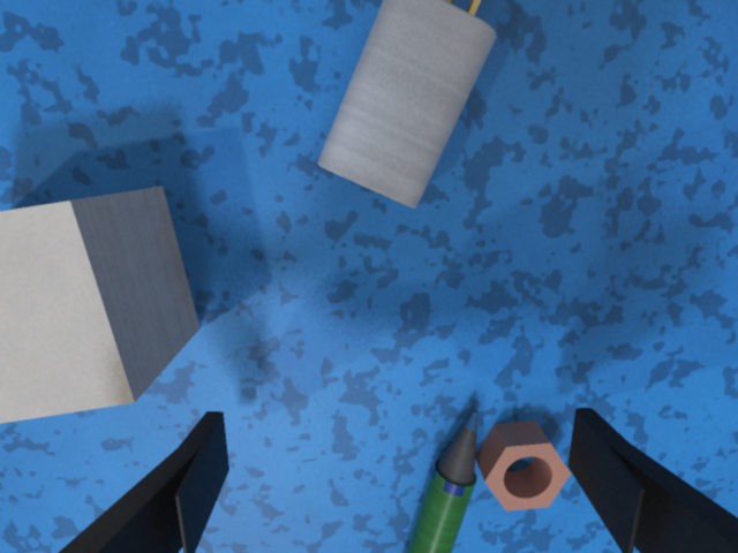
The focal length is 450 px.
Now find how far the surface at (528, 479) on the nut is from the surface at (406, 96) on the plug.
138 millimetres

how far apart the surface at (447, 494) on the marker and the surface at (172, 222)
127 millimetres

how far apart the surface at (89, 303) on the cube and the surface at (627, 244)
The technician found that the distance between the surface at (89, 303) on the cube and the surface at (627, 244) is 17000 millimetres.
Roughly 155 millimetres. The 17000 millimetres figure must have the wrong number or unit.

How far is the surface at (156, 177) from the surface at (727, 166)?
178 millimetres

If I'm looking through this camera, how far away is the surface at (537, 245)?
148 millimetres

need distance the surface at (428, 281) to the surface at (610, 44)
88 millimetres

